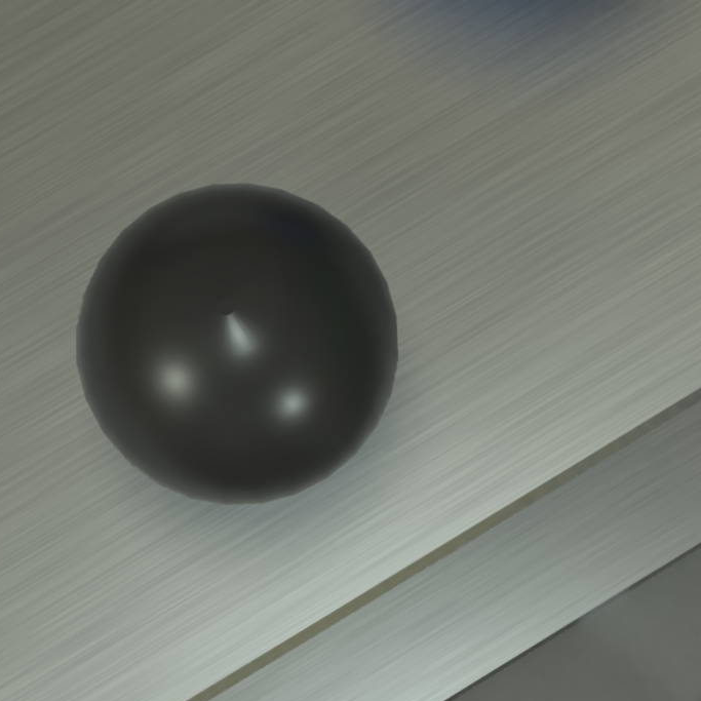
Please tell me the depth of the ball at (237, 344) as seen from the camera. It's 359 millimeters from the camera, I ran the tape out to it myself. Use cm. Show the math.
Depth ≈ 35.9 cm (your figure)
There's nothing to calculate: the depth is 35.9 cm.
